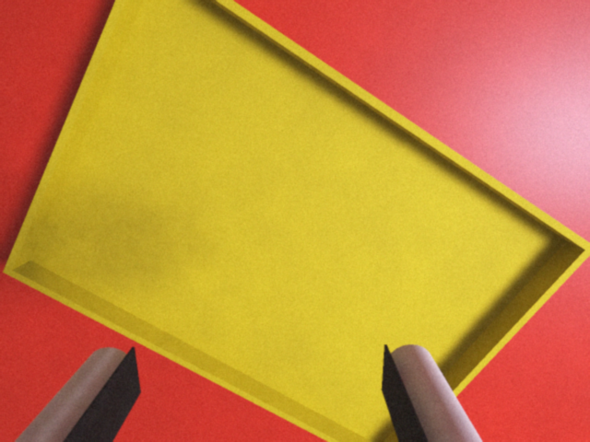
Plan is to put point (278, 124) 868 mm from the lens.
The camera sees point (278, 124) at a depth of 190 mm.
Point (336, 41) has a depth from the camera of 180 mm.
